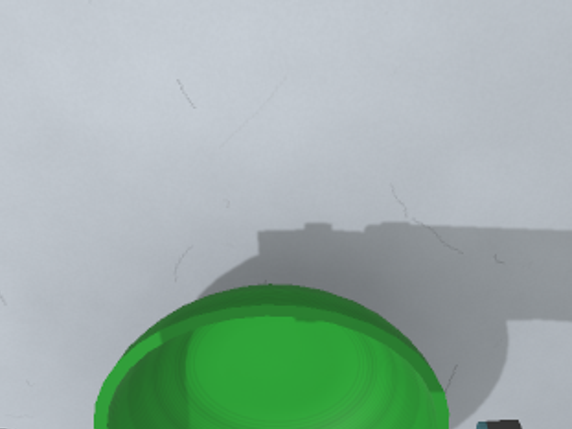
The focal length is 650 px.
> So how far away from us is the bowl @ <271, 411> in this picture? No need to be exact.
18 cm
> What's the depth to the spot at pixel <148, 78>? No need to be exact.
13 cm
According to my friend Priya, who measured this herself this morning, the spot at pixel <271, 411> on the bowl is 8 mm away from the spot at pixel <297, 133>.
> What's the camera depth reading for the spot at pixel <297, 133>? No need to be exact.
14 cm
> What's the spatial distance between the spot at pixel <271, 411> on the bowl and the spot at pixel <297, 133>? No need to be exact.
8 mm can't be right. It looks like about 8 cm.
